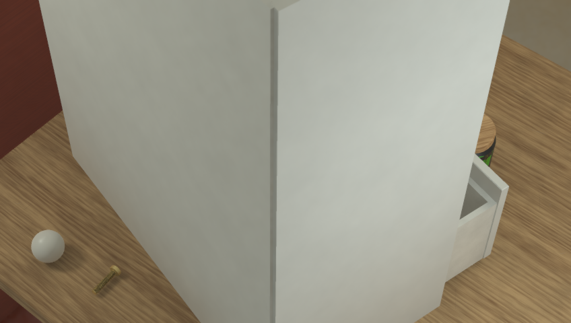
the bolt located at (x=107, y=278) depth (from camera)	145.7 centimeters
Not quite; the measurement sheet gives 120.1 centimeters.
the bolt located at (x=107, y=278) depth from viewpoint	120.1 centimeters
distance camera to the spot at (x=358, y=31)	75.2 centimeters
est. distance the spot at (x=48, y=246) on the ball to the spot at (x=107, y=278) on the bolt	7.1 centimeters
